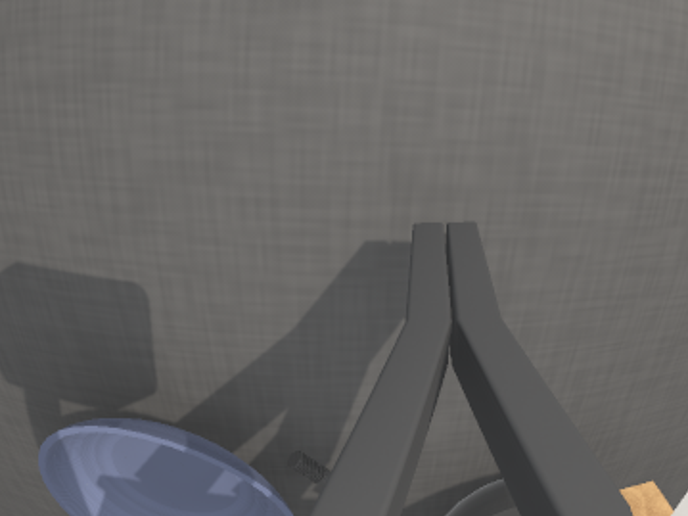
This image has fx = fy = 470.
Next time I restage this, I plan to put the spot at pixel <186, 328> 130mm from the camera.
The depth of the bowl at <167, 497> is 194mm.
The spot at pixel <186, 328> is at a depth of 154mm.
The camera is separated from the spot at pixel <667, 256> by 146mm.
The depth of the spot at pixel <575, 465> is 69mm.
